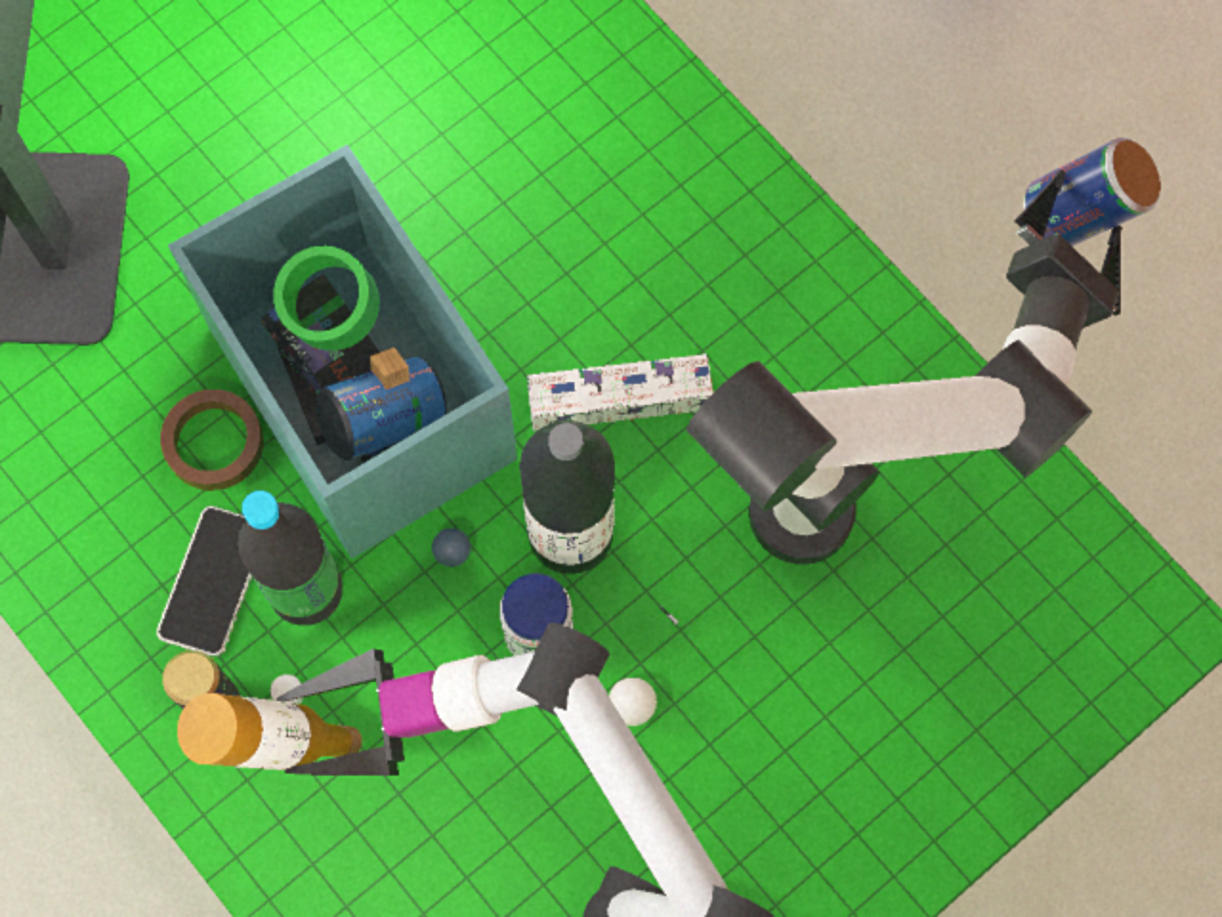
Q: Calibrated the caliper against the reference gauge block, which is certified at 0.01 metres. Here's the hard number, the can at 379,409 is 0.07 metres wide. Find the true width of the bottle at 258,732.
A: 0.06 metres
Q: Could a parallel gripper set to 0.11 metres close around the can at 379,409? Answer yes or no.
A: yes
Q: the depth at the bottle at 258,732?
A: 1.77 metres
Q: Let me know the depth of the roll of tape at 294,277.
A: 2.02 metres
